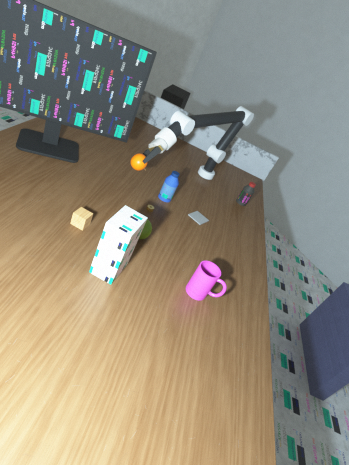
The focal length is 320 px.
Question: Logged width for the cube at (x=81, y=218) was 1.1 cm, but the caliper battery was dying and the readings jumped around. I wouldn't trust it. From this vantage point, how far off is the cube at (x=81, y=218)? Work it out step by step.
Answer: True span ≈ 5.8 cm
Endpoints: (73, 213), (90, 223)
Apparent span = √((90 − 73)² + (223 − 213)²) = 20 px
Distance from the camera = focal length × true span ÷ apparent span = 320 × 5.8 ÷ 20 = 92.8 cm
